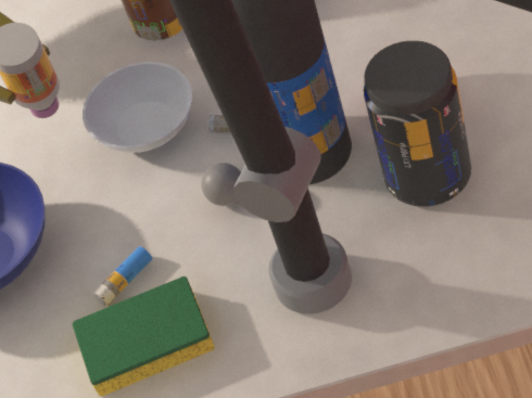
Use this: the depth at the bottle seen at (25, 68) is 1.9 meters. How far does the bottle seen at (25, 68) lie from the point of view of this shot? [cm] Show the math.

Distance = 190.0 cm (your figure)
So the depth is 190.0 cm.
